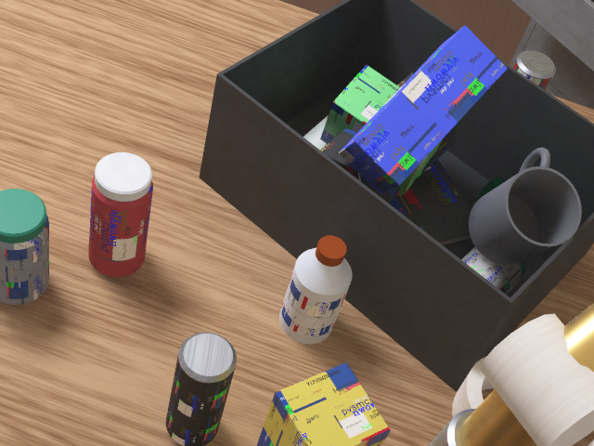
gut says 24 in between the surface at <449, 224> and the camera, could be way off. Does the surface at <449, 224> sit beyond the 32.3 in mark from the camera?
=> Yes.
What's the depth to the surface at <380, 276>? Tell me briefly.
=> About 41.4 in.
